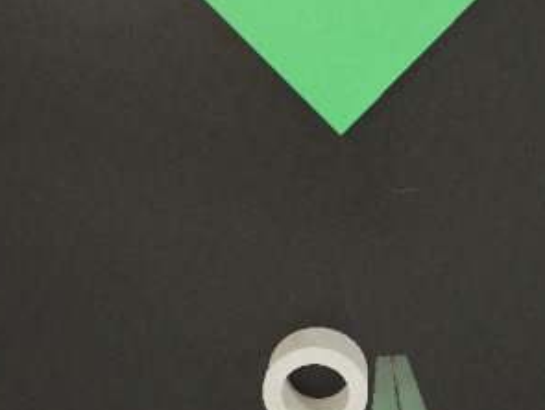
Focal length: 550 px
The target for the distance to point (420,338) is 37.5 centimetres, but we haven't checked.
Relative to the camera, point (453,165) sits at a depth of 23.2 centimetres.
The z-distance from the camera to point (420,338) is 25.6 centimetres.
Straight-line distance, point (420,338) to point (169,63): 16.9 centimetres.
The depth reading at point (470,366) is 25.5 centimetres.
